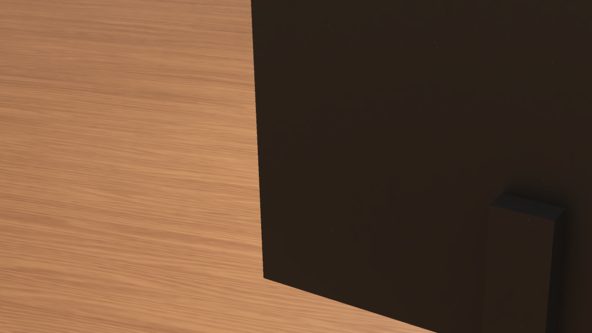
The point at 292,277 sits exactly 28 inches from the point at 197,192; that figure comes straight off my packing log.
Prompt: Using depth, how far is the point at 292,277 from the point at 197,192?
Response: 28 inches.

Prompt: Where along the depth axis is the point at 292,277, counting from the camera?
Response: 58 inches.

